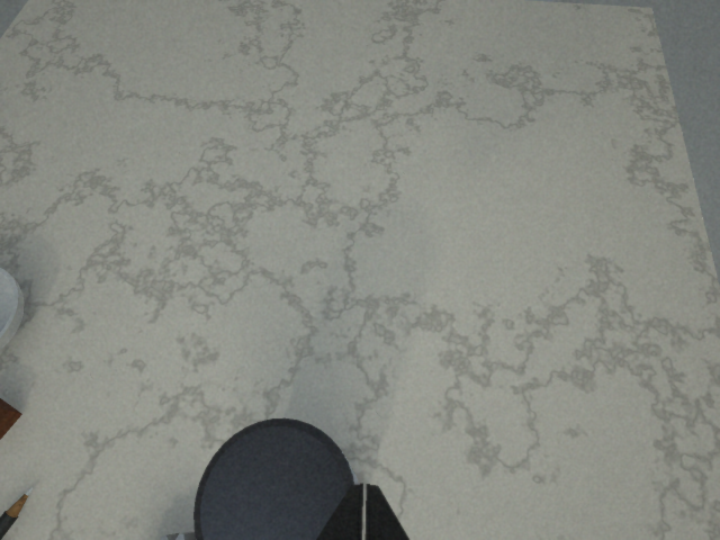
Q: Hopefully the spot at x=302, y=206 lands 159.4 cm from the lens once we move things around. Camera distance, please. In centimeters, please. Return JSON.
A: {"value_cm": 39.4}
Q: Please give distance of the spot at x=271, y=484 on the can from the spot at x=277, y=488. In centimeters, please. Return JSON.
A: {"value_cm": 0.3}
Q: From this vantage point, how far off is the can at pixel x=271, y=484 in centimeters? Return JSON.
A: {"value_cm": 18.5}
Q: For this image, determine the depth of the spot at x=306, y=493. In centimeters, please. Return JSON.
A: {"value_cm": 18.3}
